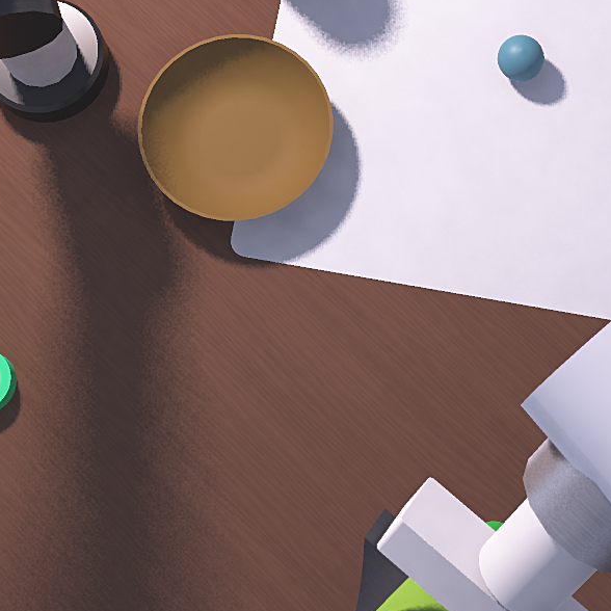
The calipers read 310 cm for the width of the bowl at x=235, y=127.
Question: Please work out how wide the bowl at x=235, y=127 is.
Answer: Roughly 16.1 cm. The 310 cm figure must have the wrong number or unit.

